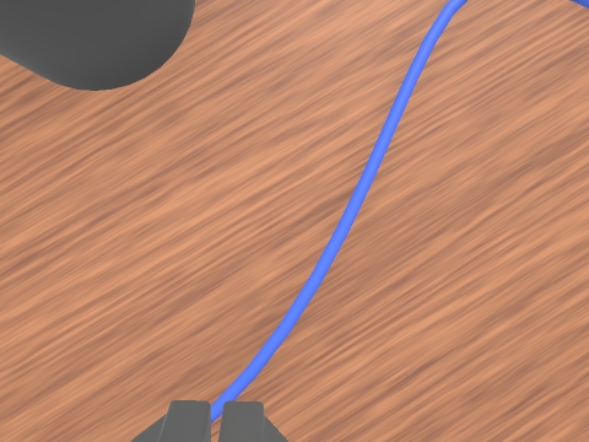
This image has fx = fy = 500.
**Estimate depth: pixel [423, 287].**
about 157 mm

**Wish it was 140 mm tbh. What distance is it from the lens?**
about 157 mm

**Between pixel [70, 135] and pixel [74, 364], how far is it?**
about 70 mm

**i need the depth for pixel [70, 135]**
about 148 mm

